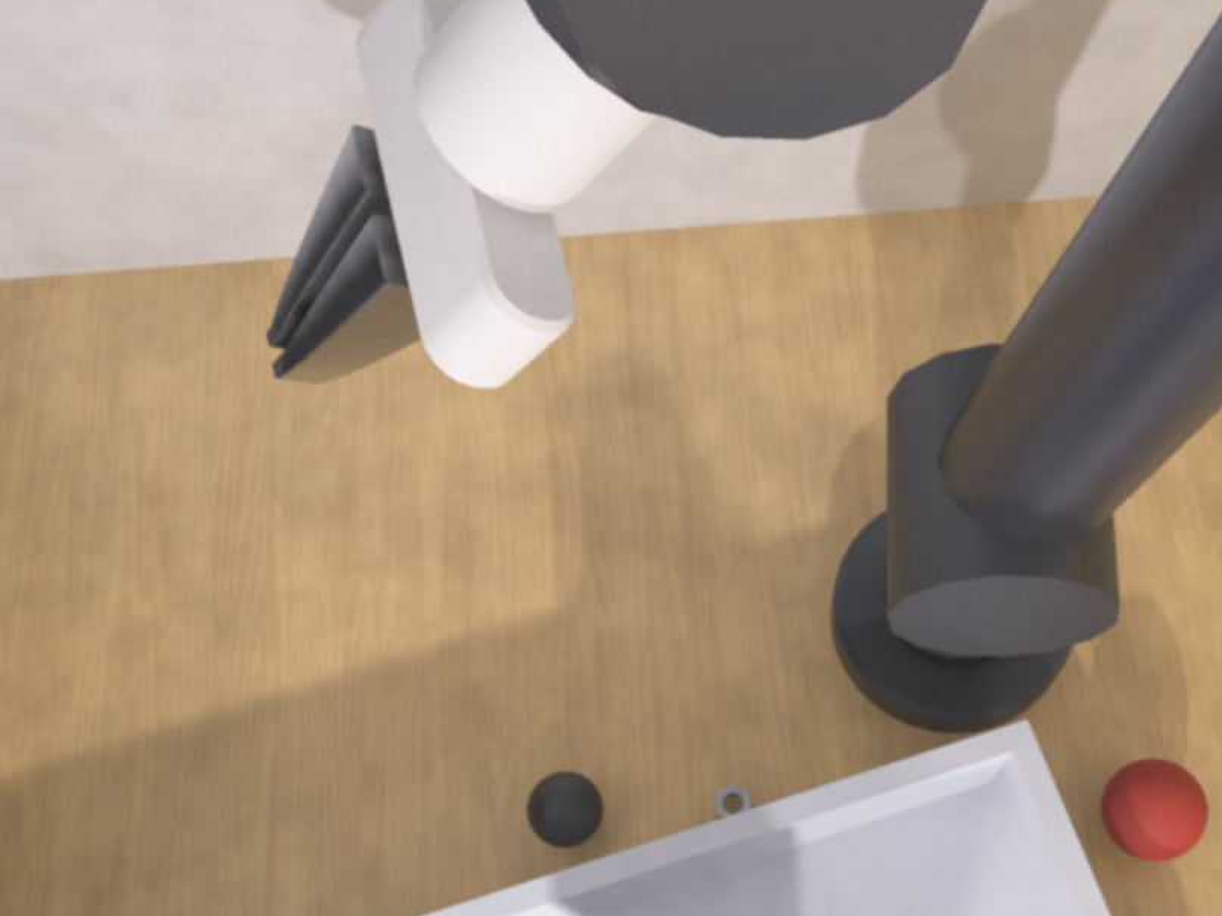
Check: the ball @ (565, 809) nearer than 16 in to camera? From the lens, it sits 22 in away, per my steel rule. No
